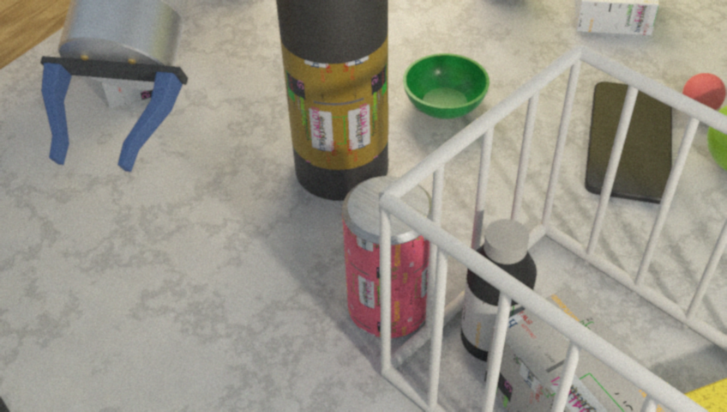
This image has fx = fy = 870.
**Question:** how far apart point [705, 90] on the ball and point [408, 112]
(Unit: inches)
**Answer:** ~11.2 in

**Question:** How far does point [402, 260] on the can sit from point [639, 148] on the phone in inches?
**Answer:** ~12.6 in

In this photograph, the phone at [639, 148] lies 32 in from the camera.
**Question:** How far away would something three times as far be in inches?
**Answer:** 96 in

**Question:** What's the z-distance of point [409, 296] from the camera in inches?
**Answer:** ~25.4 in

